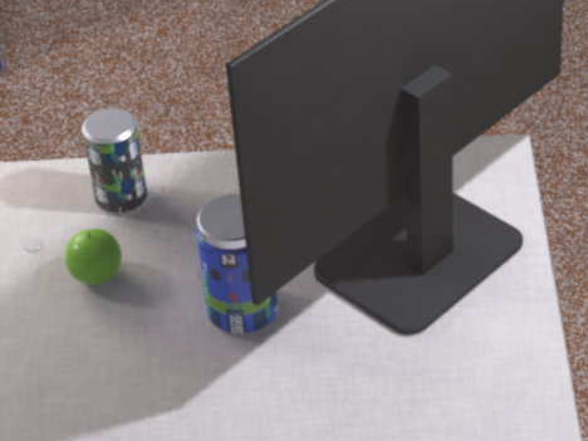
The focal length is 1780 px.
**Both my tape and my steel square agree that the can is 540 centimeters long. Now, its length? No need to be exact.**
About 13 centimeters, going by the photo. Is 540 centimeters a typo?

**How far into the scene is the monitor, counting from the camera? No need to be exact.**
195 centimeters

